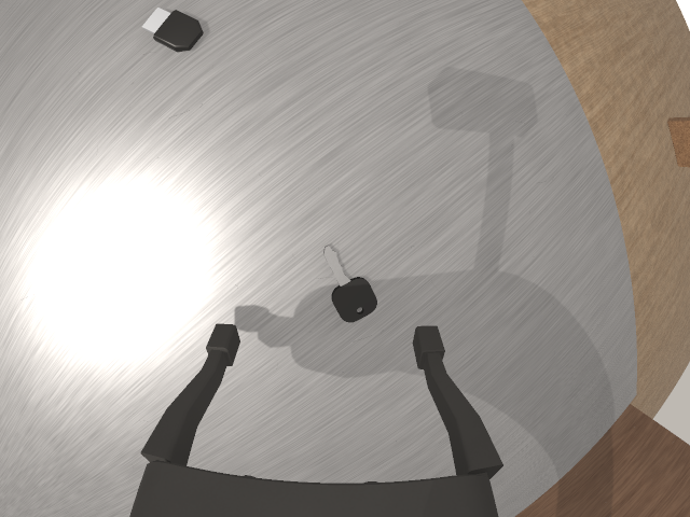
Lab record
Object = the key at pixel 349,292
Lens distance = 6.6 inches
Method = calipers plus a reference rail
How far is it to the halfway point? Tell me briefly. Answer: Going by the figure you gave, it's 3.3 inches.
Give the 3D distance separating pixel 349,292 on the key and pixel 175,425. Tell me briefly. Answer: 4.2 inches
